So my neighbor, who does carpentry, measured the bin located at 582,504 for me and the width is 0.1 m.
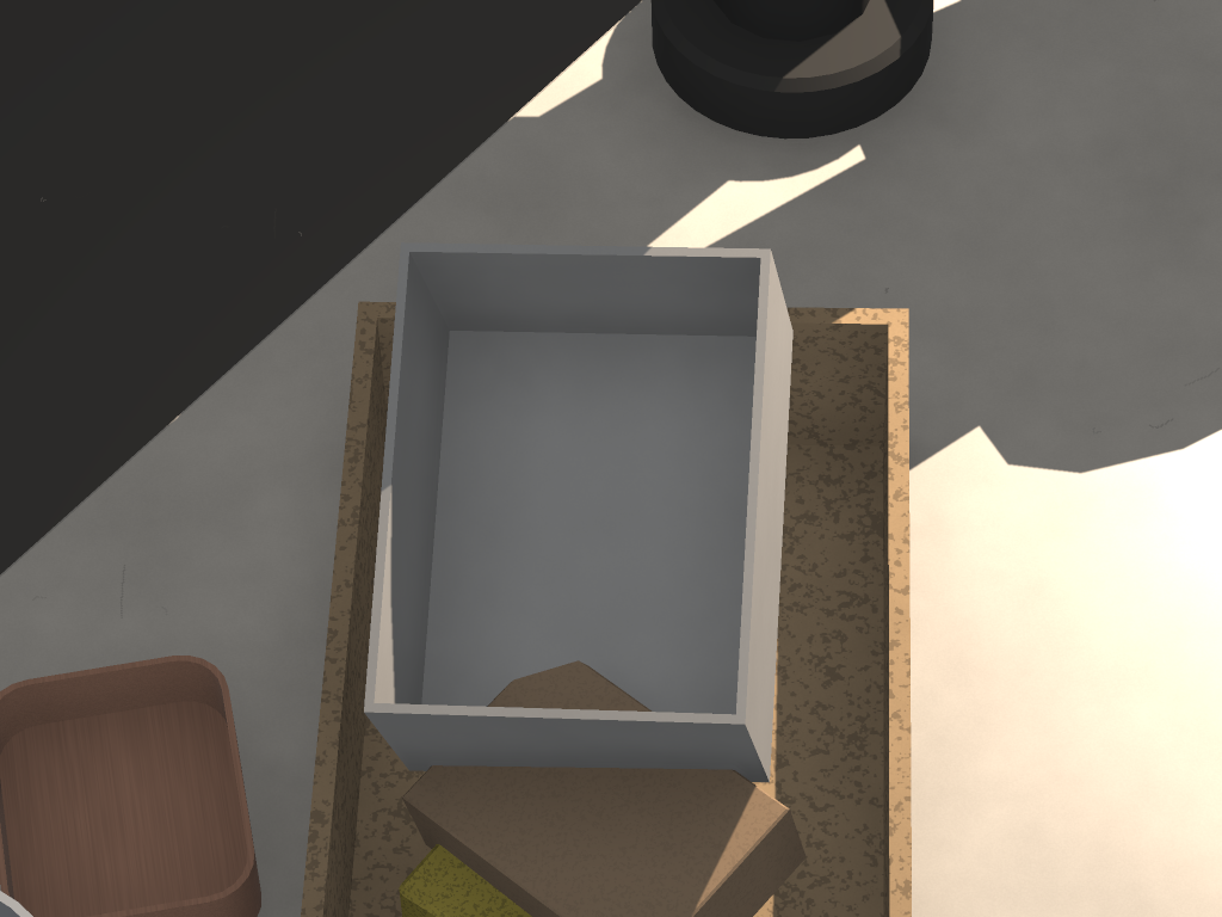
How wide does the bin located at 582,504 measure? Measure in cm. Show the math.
Actual size ≈ 10.0 cm, as given
There's nothing to calculate: the width is 10.0 cm.
